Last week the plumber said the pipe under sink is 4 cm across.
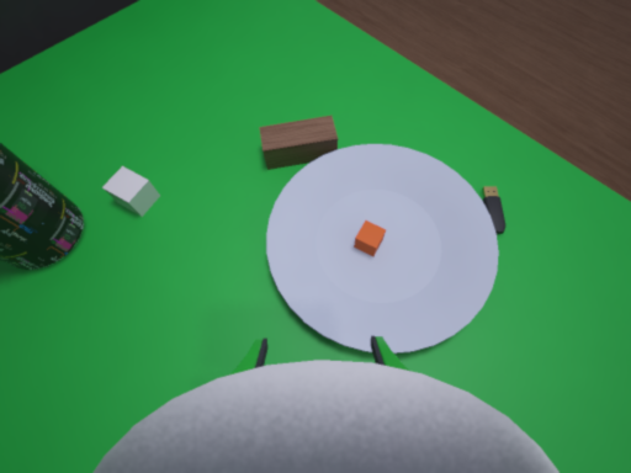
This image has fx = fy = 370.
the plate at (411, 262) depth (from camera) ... 32 cm.
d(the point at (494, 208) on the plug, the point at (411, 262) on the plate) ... 9.3 cm.
